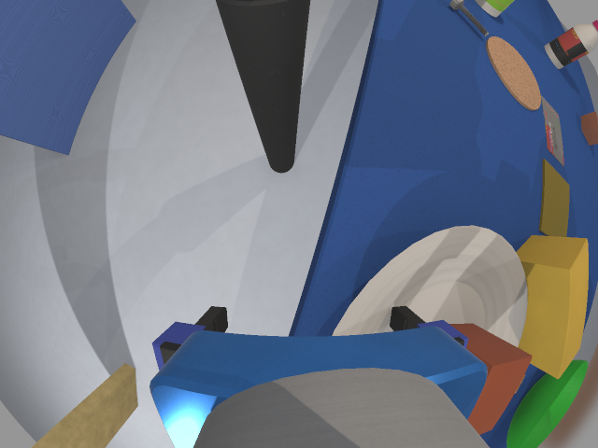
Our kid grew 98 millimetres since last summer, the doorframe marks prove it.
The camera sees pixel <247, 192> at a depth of 807 millimetres.
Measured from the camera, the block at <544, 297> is 115 millimetres away.
